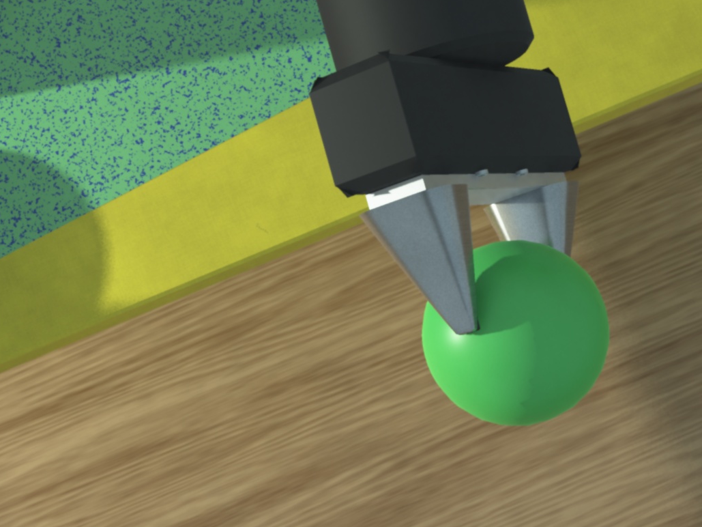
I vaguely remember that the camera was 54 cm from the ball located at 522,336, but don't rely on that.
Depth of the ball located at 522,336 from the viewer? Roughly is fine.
~59 cm.
